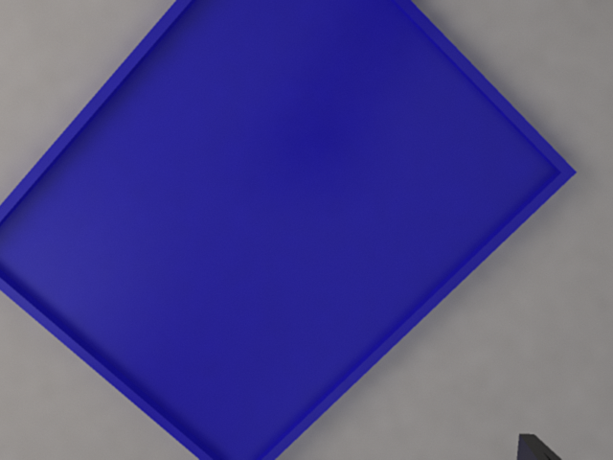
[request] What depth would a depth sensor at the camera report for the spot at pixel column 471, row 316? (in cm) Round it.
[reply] ~37 centimetres
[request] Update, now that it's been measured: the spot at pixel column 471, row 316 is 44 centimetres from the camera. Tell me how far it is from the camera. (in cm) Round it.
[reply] 44 centimetres
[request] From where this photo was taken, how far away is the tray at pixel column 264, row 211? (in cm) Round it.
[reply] ~42 centimetres
